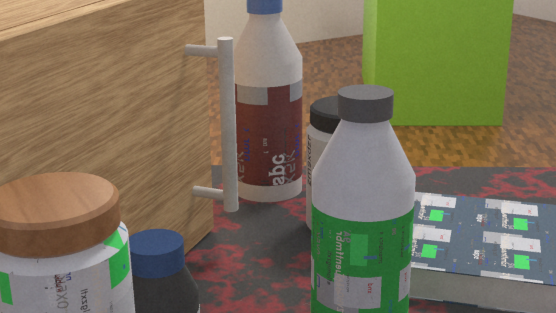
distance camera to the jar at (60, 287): 29 cm
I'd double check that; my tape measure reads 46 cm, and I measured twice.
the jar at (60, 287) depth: 46 cm
